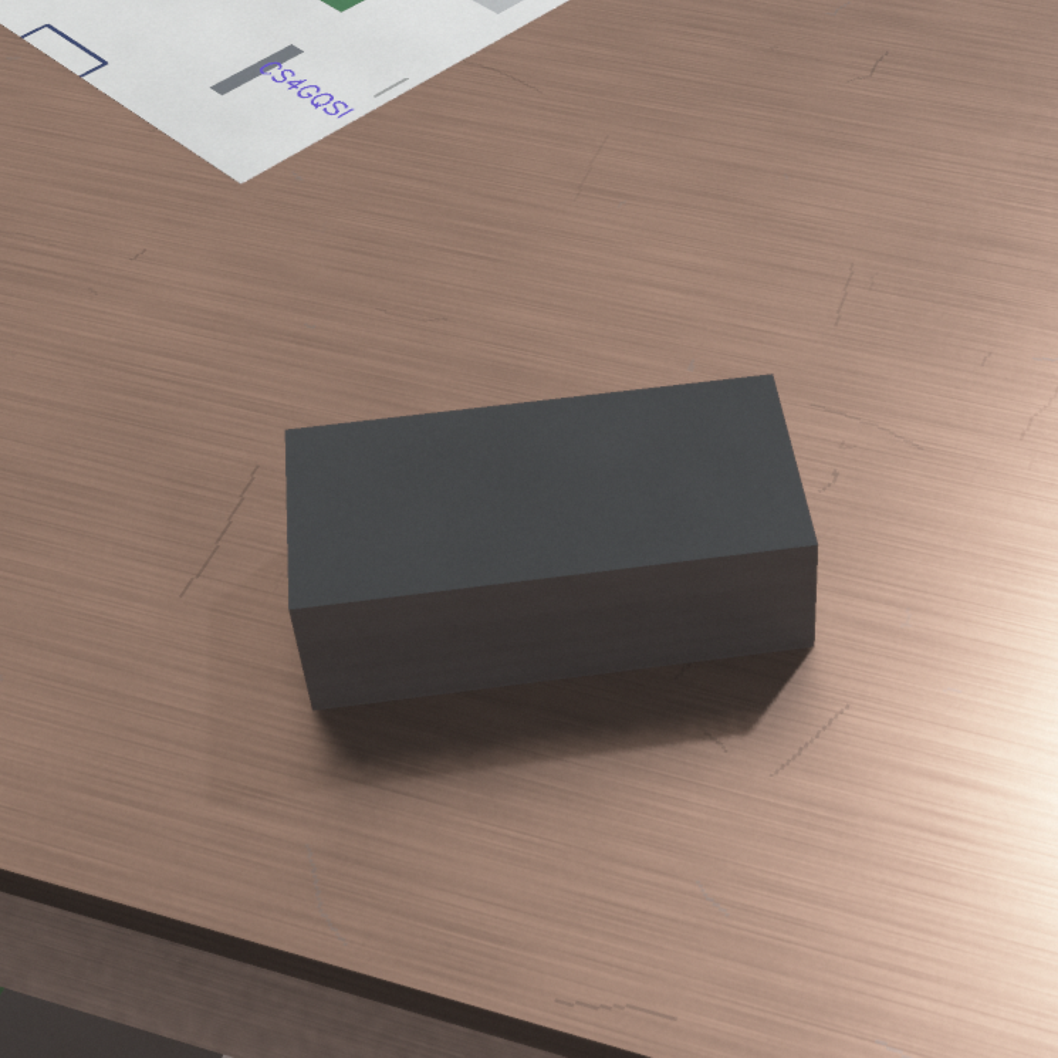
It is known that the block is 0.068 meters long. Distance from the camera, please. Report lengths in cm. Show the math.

True size: about 6.8 cm (from the question)
Endpoints: (288, 571), (809, 510)
Size in pixels = sqrt((809 - 288)^2 + (571 - 510)^2) = 525 px
Focal length: about 2090 px
Depth = focal length * true size / size in pixels = 2090 * 6.8 / 525 = 27.1 cm
